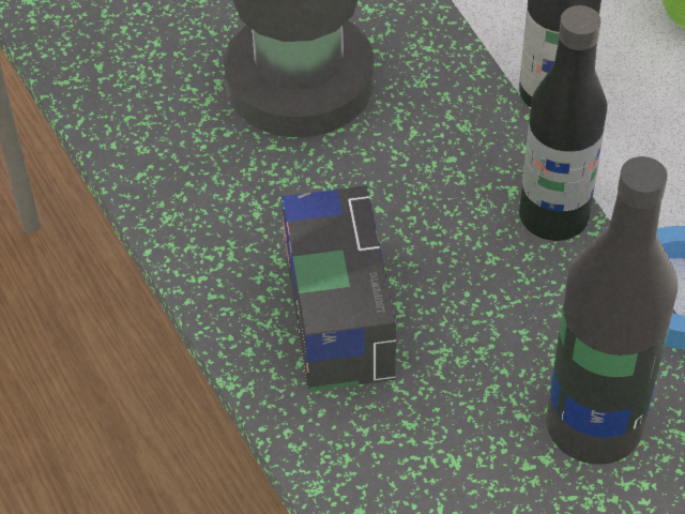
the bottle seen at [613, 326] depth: 46 inches
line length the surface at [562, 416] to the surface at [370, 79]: 15.3 inches
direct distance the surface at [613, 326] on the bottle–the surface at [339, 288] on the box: 9.5 inches
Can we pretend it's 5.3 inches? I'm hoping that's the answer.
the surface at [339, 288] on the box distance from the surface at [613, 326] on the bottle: 9.5 inches
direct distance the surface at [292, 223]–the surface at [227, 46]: 10 inches
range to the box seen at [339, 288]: 52 inches
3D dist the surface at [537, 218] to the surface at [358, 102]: 7.9 inches
